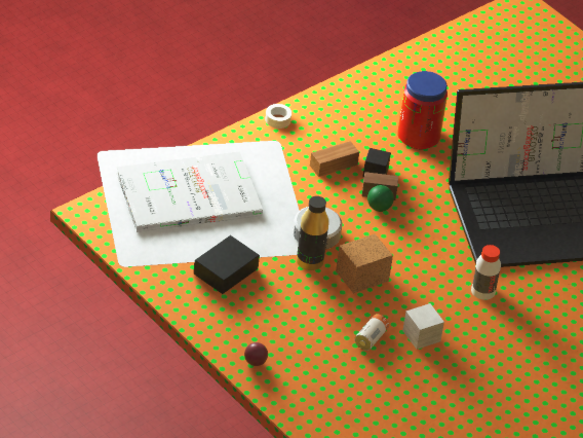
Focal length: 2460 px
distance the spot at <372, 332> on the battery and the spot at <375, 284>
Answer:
15 cm.
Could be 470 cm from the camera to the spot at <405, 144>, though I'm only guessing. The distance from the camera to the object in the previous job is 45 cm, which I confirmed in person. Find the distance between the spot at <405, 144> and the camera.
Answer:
455 cm.
